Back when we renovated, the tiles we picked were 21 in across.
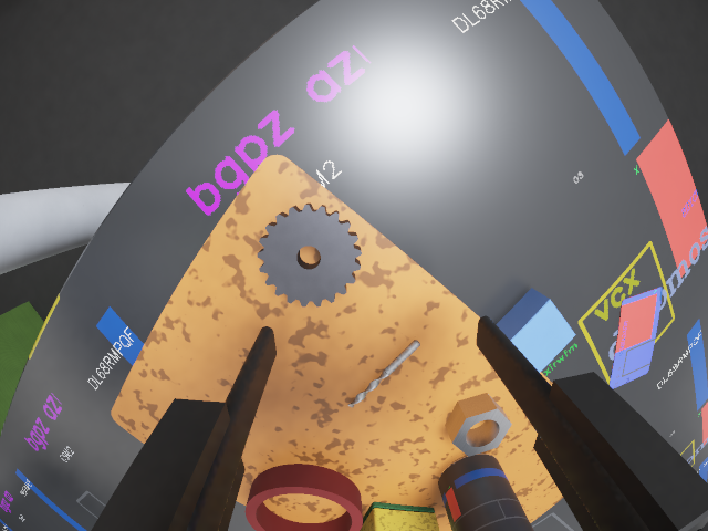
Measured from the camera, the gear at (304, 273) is 7 in away.
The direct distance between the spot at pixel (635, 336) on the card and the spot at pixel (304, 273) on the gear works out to 11 in.
